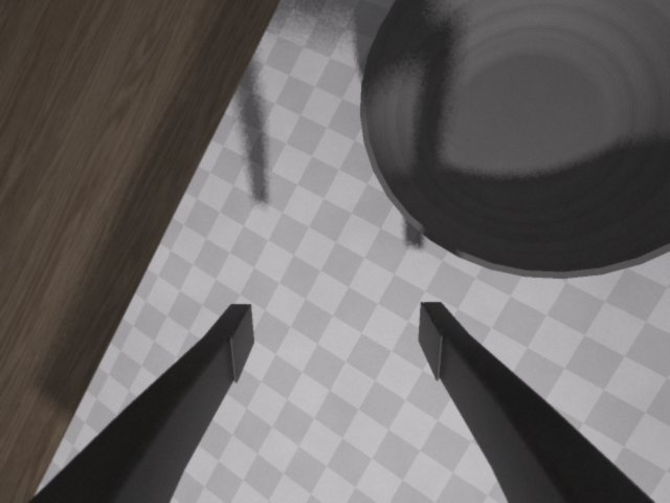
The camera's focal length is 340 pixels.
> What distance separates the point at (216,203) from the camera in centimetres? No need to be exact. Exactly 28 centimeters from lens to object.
28
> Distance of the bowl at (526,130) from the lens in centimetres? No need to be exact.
23
